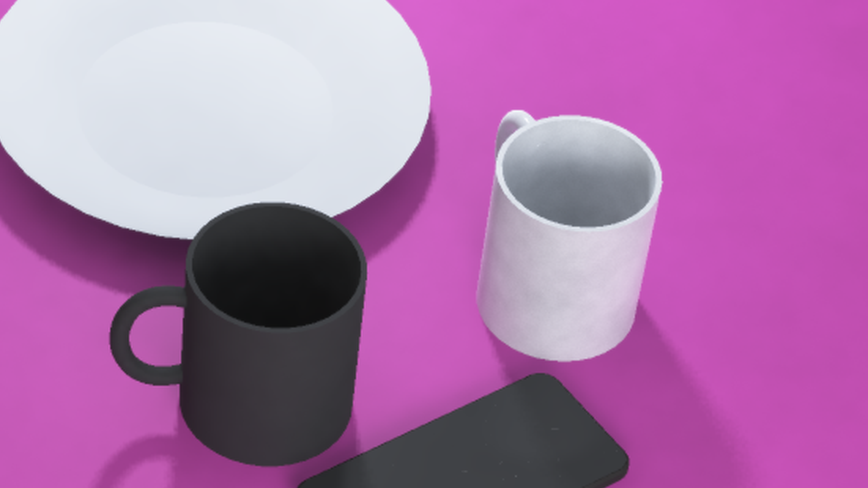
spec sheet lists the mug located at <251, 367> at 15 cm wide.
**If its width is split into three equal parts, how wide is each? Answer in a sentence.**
Going by the figure you gave, it's 5 cm.

